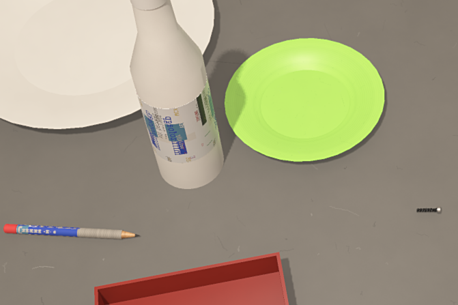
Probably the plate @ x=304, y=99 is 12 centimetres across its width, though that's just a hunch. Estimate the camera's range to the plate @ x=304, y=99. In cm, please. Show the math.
Actual size: about 15.1 cm
Edge pixels: (225, 99), (383, 99)
Size in the image = 383 - 225 = 158 px
Focal length: about 980 px
Depth = focal length * actual size / size in the image = 980 * 15.1 / 158 = 93.7 cm
